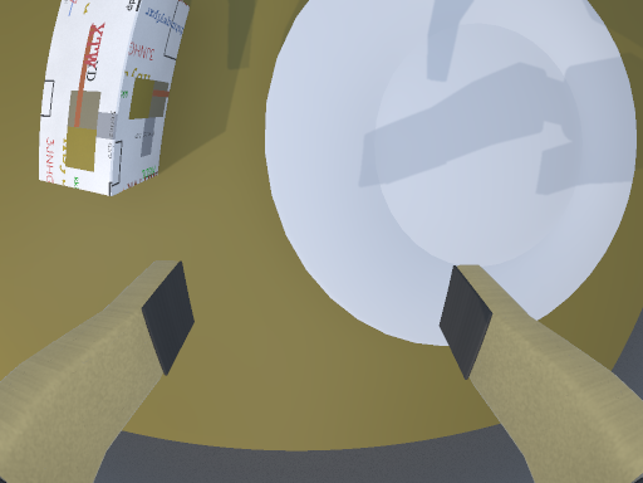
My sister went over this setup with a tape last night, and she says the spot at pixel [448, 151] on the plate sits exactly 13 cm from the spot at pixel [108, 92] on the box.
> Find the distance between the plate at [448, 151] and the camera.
12.2 cm
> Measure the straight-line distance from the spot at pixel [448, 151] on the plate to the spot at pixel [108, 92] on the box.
13 cm
